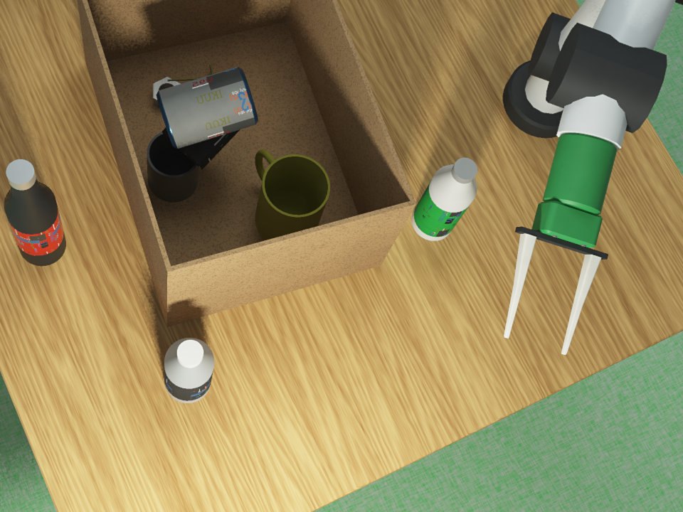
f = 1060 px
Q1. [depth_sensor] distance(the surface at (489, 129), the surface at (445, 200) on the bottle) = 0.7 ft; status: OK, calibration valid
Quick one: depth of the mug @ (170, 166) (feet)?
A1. Approx. 4.2 ft

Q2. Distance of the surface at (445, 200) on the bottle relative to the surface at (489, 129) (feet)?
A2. 0.7 ft

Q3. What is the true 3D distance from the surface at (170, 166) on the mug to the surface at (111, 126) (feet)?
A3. Approx. 0.3 ft

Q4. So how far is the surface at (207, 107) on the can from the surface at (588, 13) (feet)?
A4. Approx. 1.4 ft

